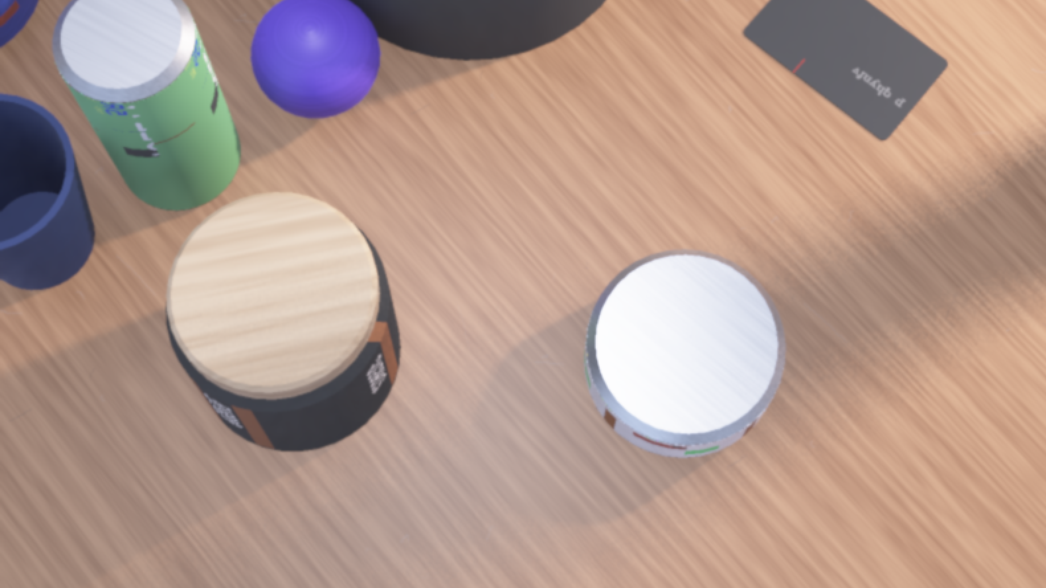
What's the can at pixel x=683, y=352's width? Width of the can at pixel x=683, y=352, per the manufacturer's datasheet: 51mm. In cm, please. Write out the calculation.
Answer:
Real size = 5.1 cm (given)
No estimate is needed, so the answer is 5.1 cm.
